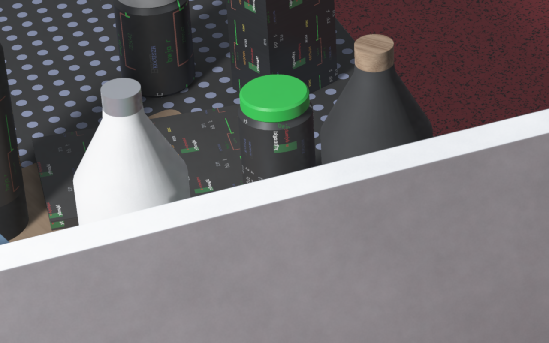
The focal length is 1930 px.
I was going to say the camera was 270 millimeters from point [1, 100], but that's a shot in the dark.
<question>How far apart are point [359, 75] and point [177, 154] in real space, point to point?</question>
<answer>around 151 millimeters</answer>
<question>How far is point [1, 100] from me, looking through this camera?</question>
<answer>around 1748 millimeters</answer>
